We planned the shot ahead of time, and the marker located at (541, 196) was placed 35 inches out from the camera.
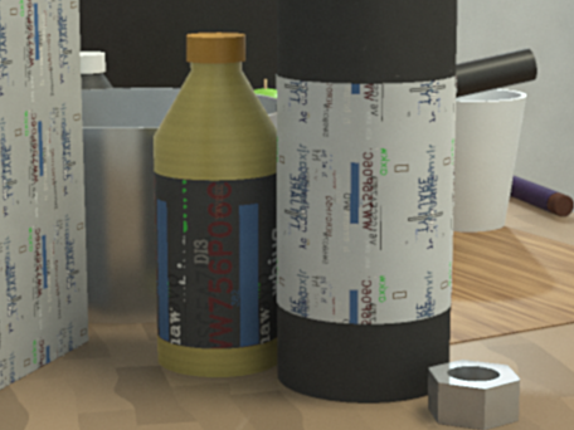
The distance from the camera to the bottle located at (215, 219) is 21.8 inches.
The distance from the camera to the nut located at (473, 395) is 20.1 inches.
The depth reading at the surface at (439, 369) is 20.9 inches.
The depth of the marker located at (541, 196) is 35 inches.
